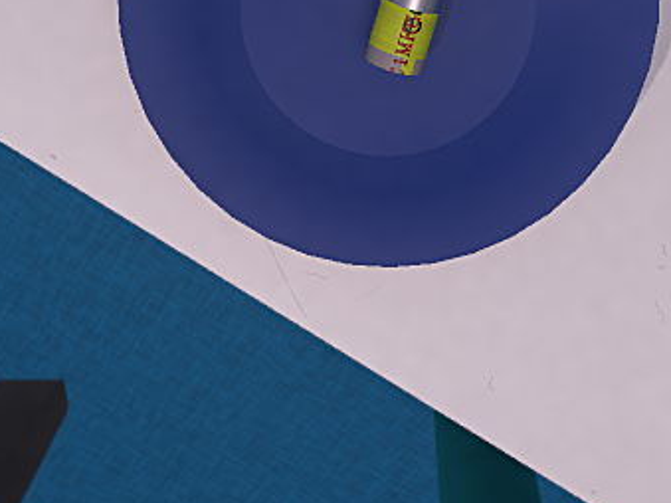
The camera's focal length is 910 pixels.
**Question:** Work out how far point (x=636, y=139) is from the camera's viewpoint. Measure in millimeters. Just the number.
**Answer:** 430

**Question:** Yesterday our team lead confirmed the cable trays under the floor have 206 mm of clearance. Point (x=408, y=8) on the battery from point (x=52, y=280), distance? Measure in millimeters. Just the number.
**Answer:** 1221

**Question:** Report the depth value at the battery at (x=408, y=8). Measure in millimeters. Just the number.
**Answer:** 382

